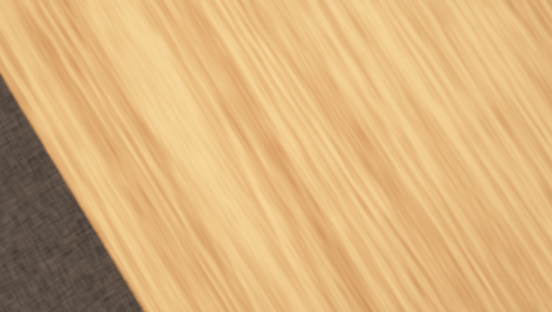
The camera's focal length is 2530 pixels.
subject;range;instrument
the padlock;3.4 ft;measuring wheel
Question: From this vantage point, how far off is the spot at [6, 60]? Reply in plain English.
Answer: I'd say 8.3 ft.

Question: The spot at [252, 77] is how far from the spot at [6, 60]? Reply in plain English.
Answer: Around 0.8 ft.

